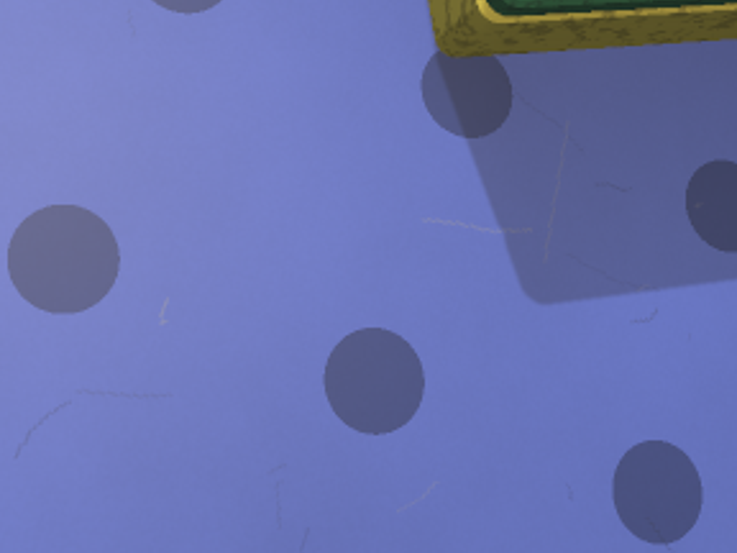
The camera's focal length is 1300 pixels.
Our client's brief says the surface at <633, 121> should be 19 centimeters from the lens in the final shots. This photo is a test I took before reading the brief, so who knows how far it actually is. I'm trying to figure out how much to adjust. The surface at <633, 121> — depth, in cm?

That's 22.6 centimeters.

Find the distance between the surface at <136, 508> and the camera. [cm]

I'd estimate 18.9 centimeters.

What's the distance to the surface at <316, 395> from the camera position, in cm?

The camera is 20 centimeters from the surface at <316, 395>.

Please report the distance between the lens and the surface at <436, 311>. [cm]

Close to 20.9 centimeters.

